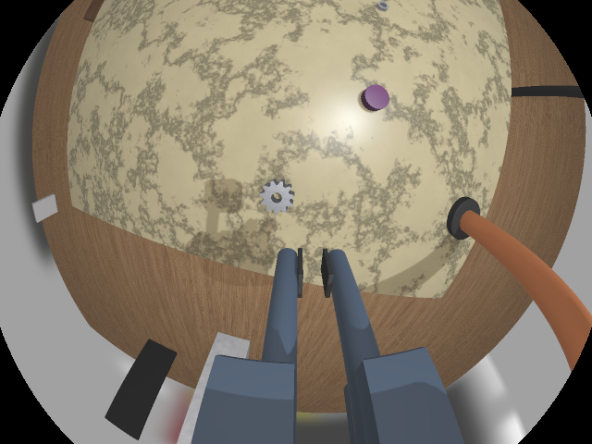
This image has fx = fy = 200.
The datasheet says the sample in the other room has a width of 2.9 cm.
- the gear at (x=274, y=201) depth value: 29.8 cm
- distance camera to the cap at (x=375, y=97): 22.3 cm
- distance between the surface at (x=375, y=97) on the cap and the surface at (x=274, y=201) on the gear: 21.9 cm
